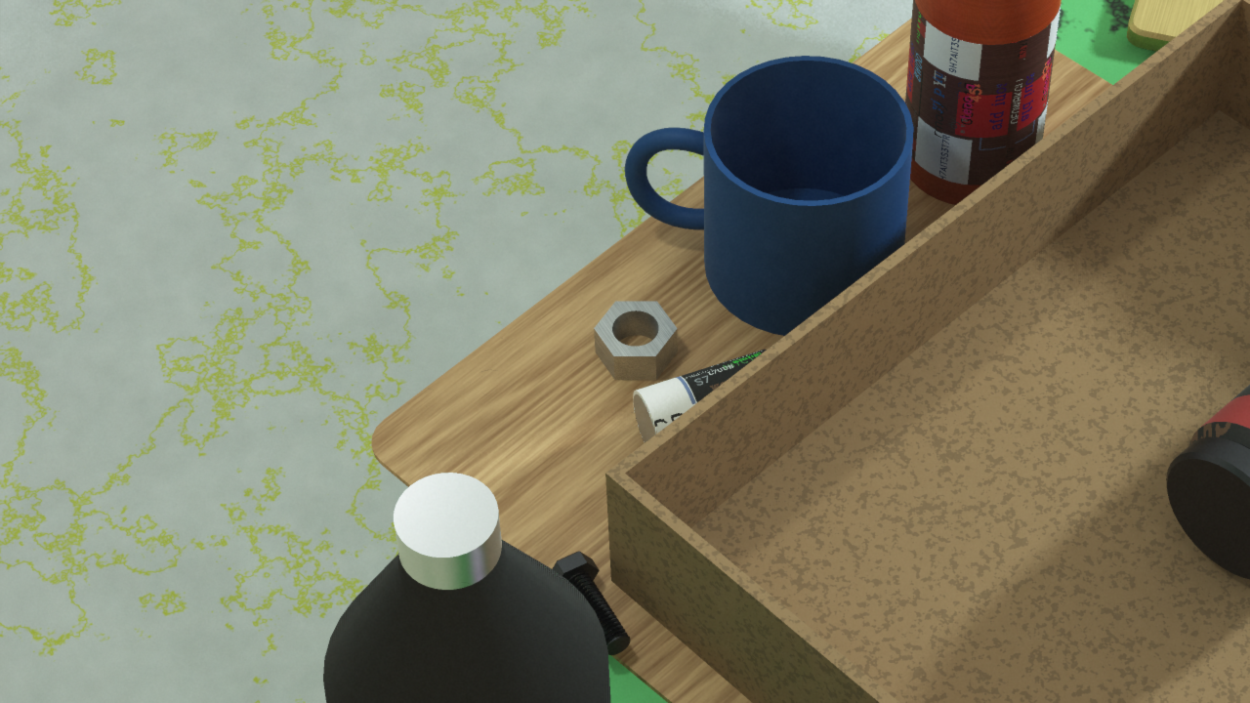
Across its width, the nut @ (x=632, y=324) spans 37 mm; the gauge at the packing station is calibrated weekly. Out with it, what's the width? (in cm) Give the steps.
Actual size ≈ 3.7 cm (your figure)
No estimate is needed, so the answer is 3.7 cm.
